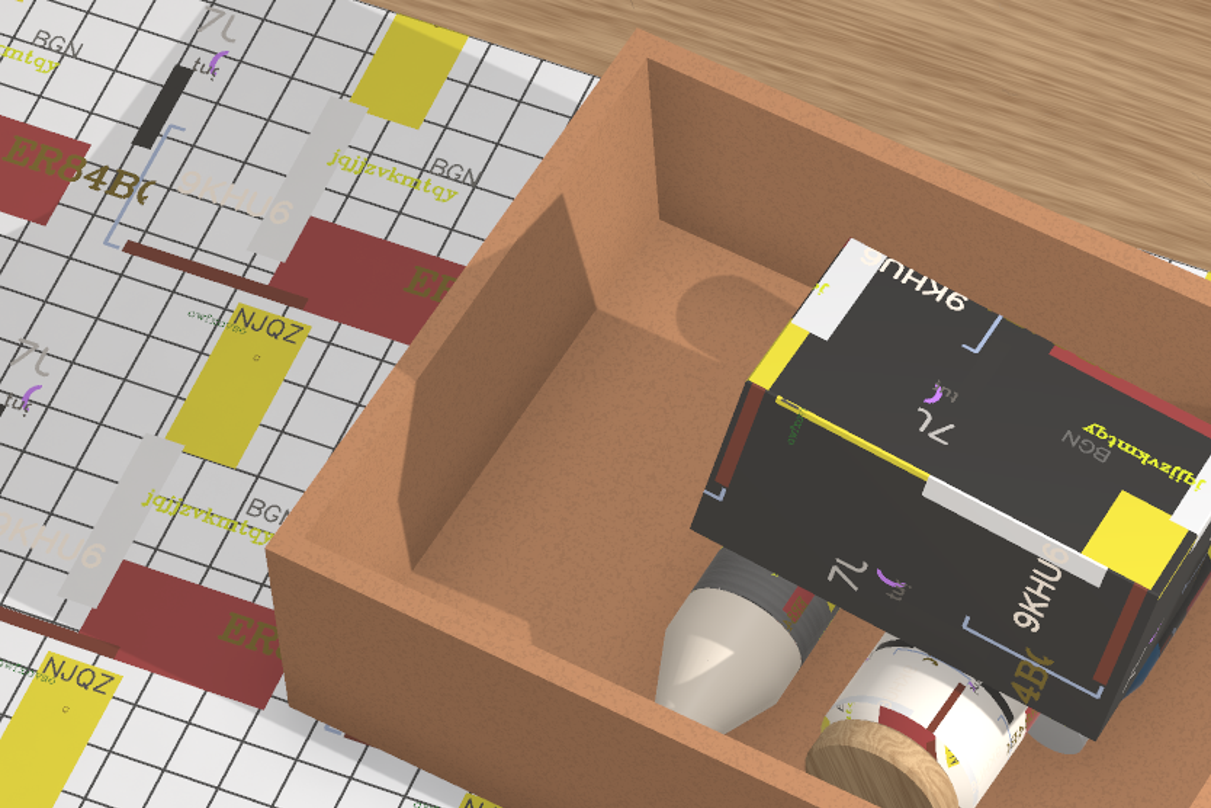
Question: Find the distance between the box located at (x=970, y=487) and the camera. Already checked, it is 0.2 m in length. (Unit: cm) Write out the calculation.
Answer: True span = 20.0 cm (your figure)
Edges: (752, 373), (1184, 599)
Span in the image = sqrt((1184 - 752)^2 + (599 - 373)^2) = 488 px
Focal length ≈ 8410 px
Depth = focal length * true span / span in the image = 8410 * 20.0 / 488 = 344.7 cm
